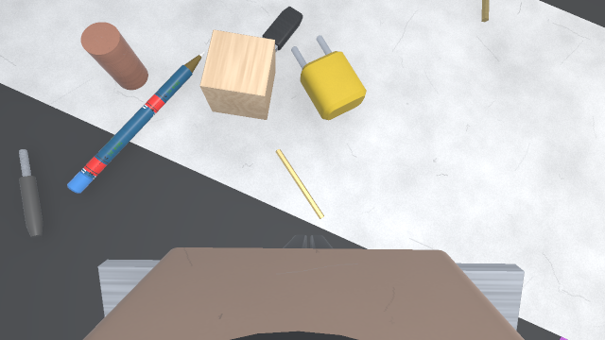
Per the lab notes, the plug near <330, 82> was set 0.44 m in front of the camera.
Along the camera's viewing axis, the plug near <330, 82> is 0.44 m out.
